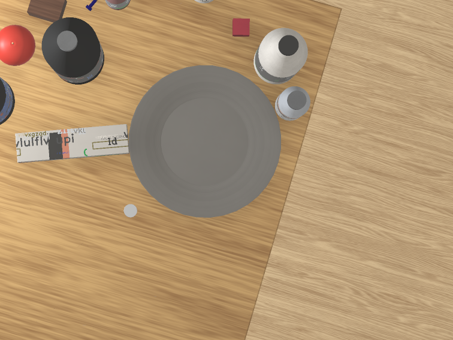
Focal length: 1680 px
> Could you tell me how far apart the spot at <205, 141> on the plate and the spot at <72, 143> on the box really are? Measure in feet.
~0.7 ft
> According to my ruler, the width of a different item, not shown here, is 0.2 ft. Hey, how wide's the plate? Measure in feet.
Close to 0.8 ft.
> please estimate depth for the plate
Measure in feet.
9.2 ft or so.
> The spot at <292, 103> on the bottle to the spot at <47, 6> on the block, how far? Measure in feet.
The distance is about 1.5 ft.
